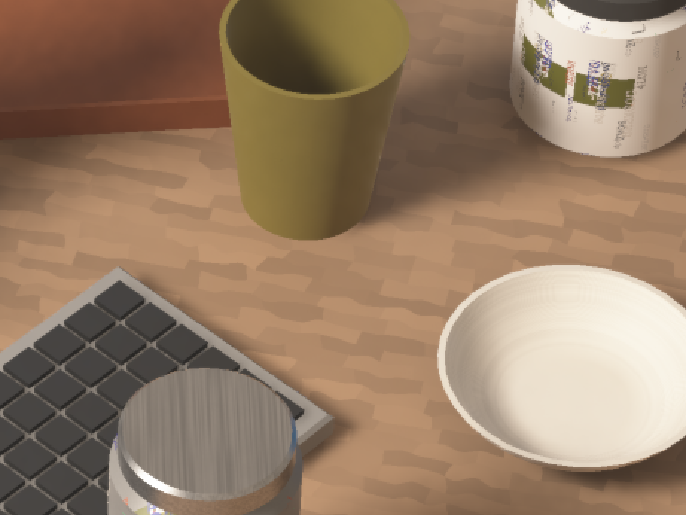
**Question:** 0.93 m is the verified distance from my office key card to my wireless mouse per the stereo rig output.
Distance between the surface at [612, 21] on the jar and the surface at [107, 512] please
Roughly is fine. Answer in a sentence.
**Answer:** It's about 0.4 m.

